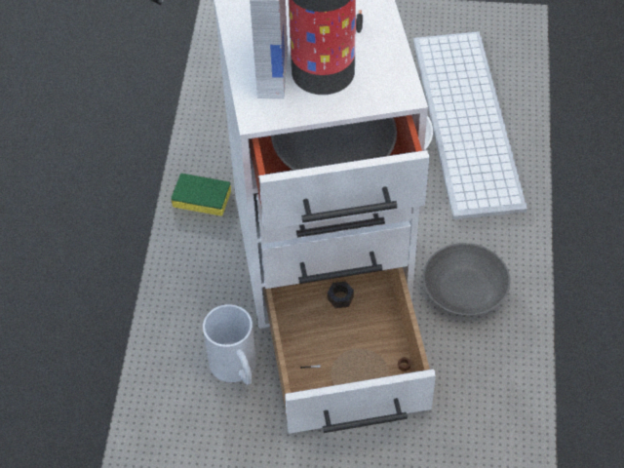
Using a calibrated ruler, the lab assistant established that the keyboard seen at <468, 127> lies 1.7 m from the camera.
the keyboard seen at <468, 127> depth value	1.7 m
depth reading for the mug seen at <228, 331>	1.5 m
